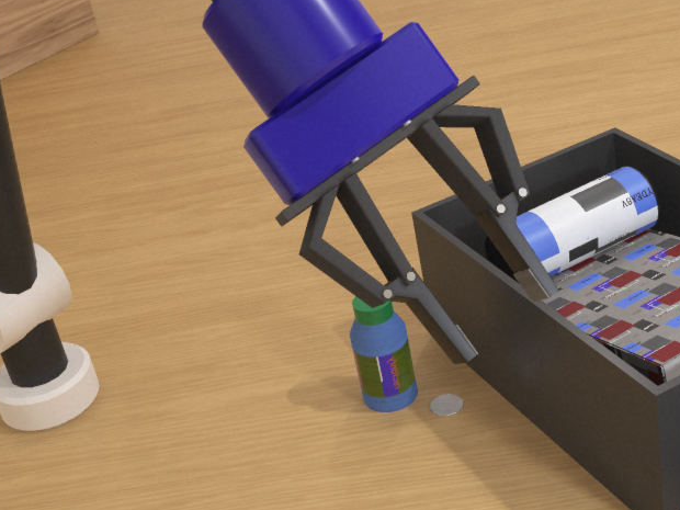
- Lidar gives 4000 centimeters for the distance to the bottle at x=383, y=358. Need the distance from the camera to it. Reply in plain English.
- Roughly 92.9 centimeters. The 4000 centimeters figure must have the wrong number or unit.
